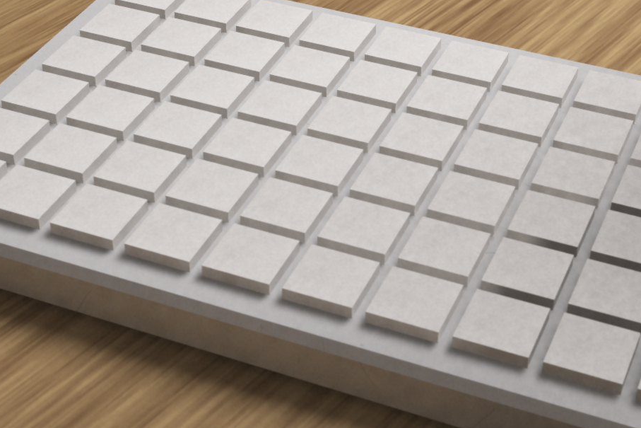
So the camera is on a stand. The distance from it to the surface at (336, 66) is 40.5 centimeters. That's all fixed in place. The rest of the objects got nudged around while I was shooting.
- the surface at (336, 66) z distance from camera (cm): 40.5
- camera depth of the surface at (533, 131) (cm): 37.9
